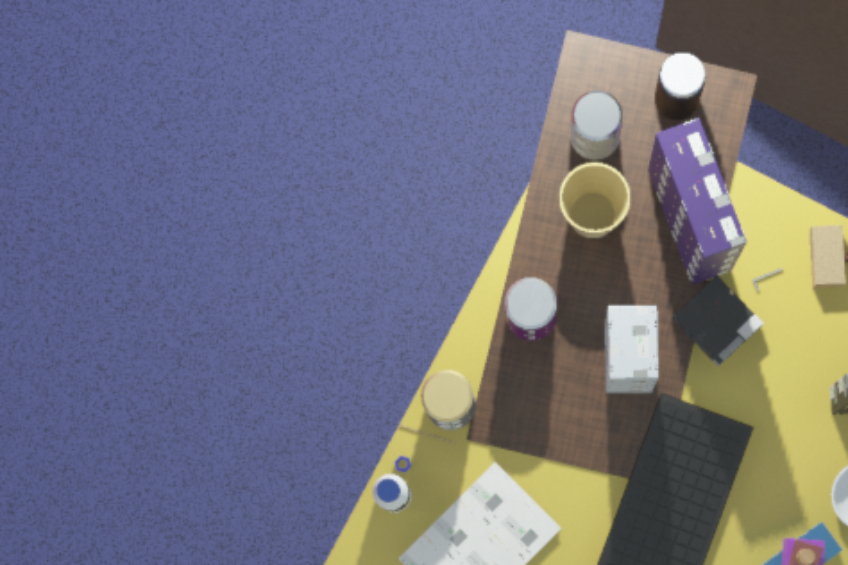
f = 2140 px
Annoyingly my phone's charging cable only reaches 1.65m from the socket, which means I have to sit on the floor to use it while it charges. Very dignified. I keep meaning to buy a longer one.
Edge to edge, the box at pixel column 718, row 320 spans 0.08m.
